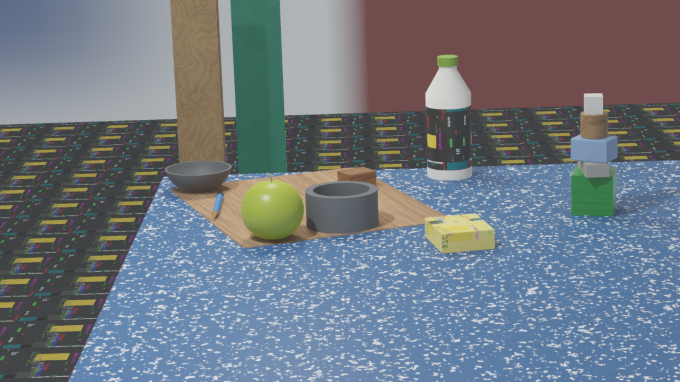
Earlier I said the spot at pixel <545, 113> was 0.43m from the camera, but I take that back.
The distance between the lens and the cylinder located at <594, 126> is 2.23m.
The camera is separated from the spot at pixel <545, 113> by 6.79m.
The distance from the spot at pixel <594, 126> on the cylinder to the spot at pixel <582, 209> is 0.11m.
